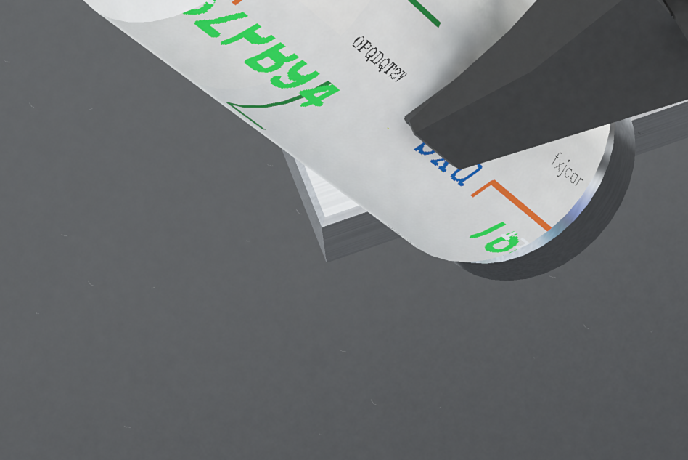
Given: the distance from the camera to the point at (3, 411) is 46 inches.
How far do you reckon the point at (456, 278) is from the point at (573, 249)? 31.5 inches
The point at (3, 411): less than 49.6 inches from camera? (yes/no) yes
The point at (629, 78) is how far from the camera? 13.1 inches
